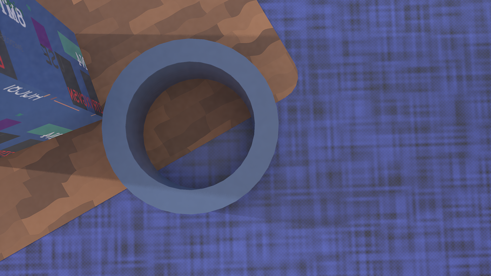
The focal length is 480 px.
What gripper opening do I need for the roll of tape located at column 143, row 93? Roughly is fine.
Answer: ~10 centimetres
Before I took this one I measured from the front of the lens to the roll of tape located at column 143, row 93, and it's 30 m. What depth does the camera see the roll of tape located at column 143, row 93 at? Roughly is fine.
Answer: That 30 m doesn't fit this picture. I'd estimate 30 centimetres.
